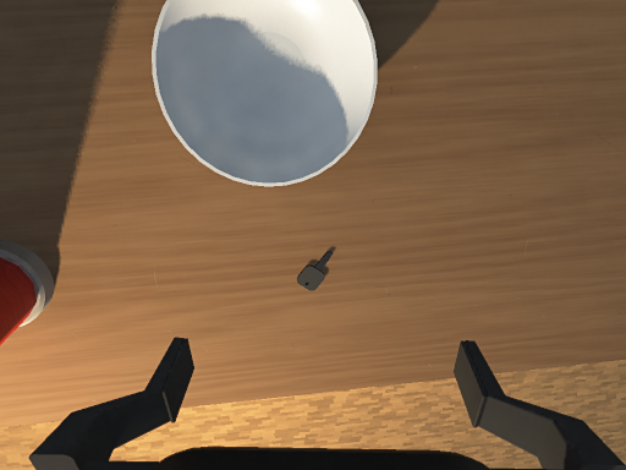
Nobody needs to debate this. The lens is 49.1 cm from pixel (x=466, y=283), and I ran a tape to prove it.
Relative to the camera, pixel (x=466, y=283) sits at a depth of 49.1 cm.
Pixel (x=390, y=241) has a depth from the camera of 45.9 cm.
